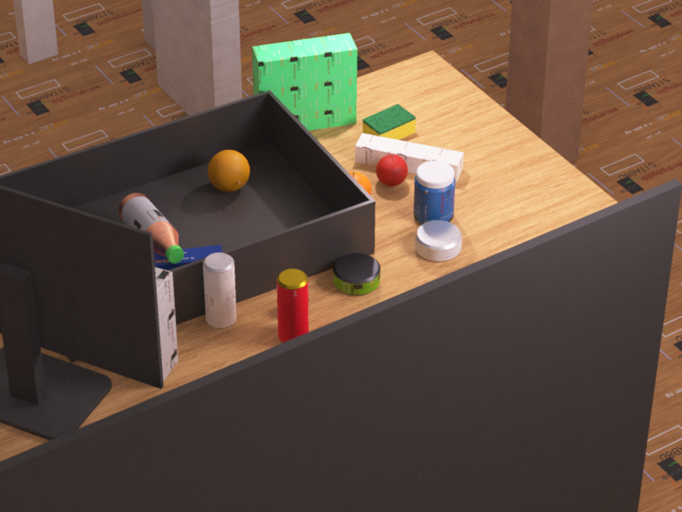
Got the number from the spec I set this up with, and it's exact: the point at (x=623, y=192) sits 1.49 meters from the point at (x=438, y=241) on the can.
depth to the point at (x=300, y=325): 3.04 meters
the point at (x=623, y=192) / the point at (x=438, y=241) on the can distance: 1.49 meters
